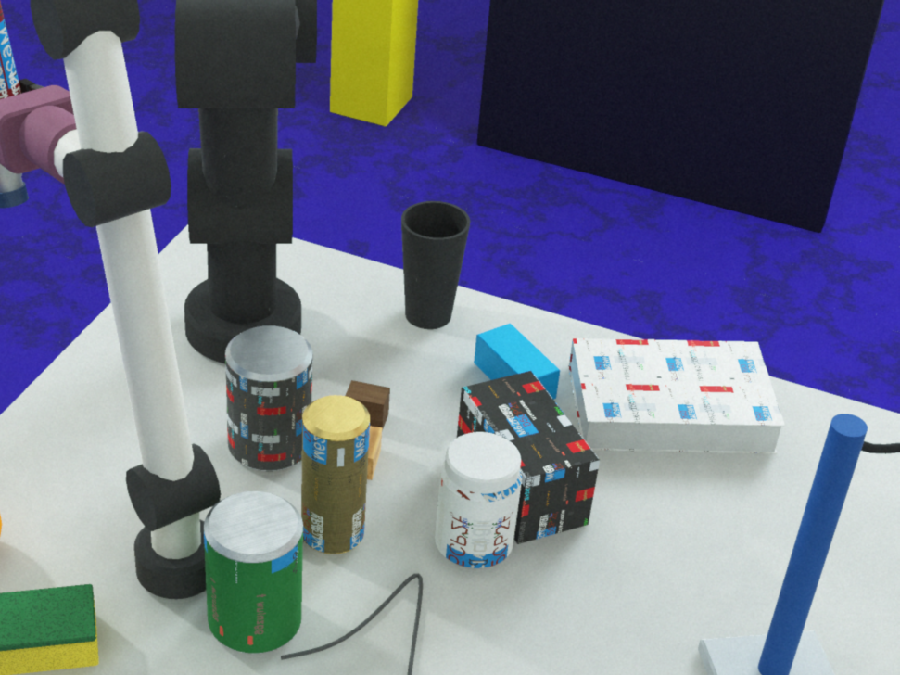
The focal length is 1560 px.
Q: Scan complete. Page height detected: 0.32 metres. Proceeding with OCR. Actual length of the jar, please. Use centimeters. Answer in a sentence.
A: It's 11.1 cm long.
